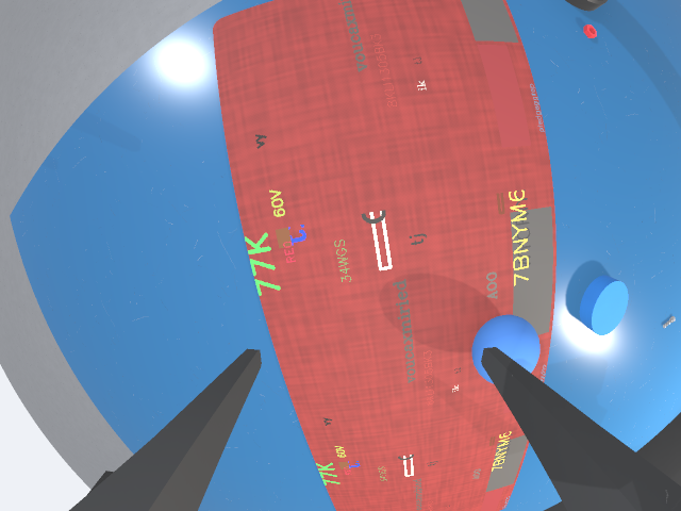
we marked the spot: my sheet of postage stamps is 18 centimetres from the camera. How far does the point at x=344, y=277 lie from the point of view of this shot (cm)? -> 22.6 centimetres
